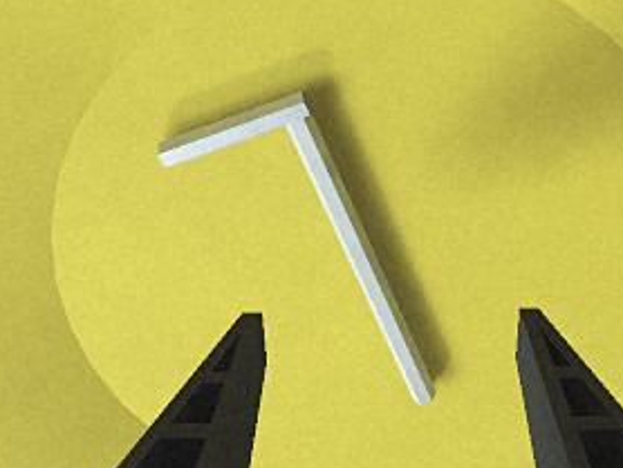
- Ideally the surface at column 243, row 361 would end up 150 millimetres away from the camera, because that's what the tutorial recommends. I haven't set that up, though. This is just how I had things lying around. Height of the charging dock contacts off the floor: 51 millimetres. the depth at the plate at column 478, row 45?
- 145 millimetres
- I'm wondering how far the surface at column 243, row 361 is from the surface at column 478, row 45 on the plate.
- 74 millimetres
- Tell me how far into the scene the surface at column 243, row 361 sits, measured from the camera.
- 125 millimetres
